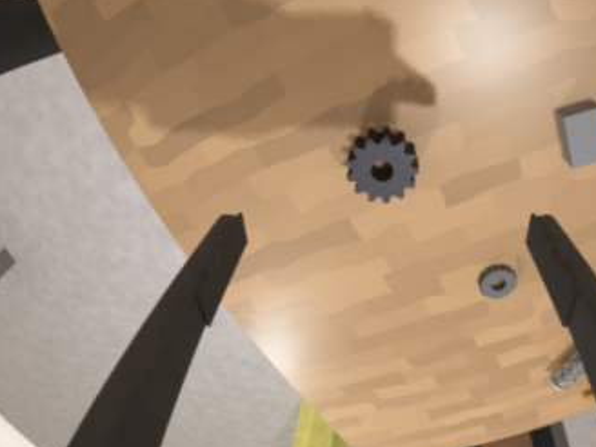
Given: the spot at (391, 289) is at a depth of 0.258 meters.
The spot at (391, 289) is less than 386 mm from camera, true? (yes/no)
Yes.
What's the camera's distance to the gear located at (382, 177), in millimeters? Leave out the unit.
209
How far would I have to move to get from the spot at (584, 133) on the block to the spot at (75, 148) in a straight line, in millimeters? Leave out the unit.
1333
